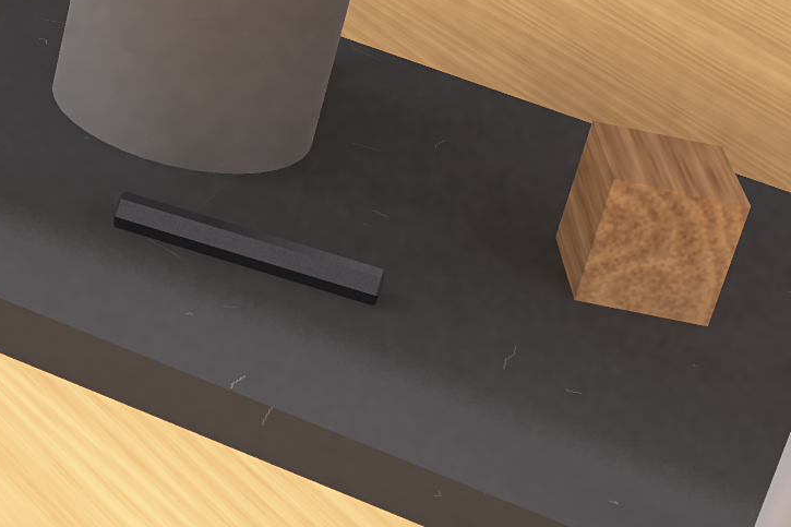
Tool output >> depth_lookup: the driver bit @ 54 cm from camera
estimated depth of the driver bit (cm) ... 54
